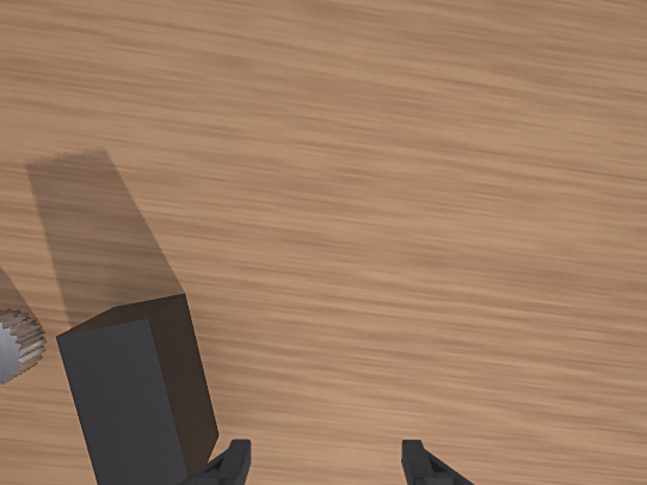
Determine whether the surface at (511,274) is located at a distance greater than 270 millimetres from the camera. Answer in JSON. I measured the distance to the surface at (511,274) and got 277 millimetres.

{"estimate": true}

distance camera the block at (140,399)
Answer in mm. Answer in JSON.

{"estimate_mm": 220}

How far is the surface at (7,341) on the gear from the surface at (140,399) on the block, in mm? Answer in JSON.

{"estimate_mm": 100}

